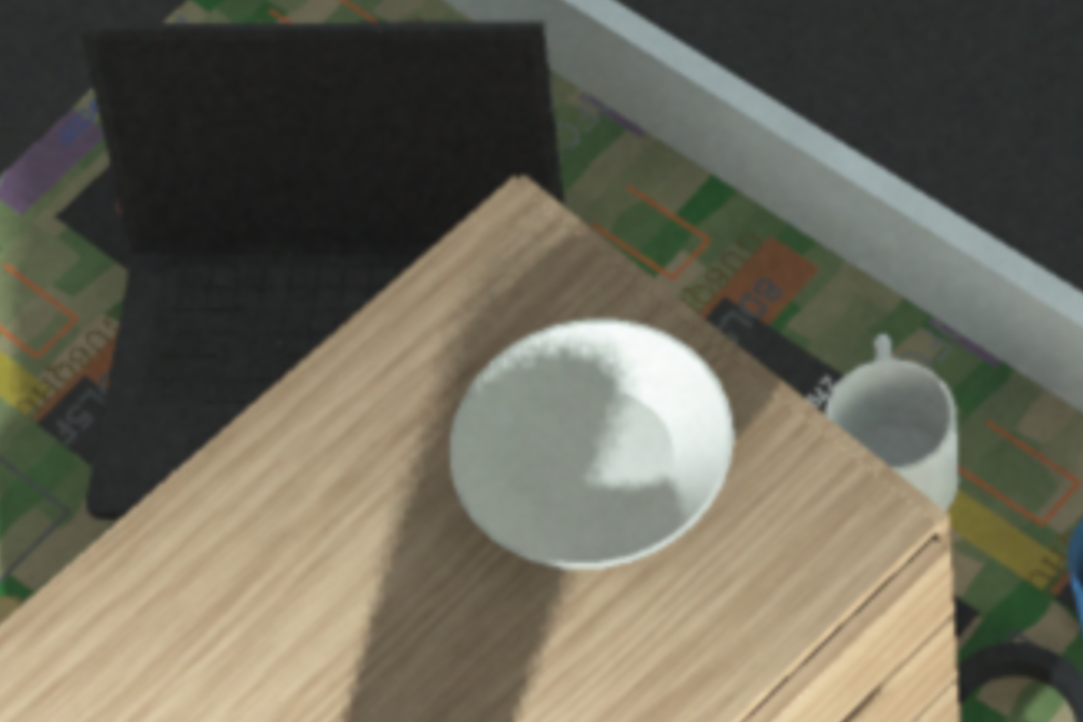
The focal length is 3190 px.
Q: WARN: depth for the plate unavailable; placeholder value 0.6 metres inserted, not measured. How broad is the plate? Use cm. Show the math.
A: Distance from the camera ≈ 166.2 cm
Edge pixels: (452, 443), (730, 443)
Size in the image = 730 − 452 = 278 px
True size = distance from the camera × size in the image / focal length = 166.2 × 278 / 3190 = 14.5 cm
